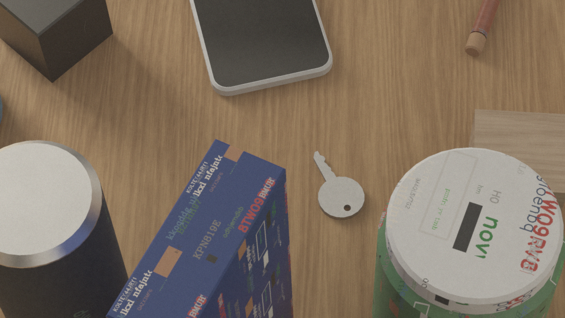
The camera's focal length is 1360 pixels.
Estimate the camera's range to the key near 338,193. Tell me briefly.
Depth: 751 mm.
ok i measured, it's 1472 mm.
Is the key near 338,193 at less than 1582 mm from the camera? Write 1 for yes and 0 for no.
1
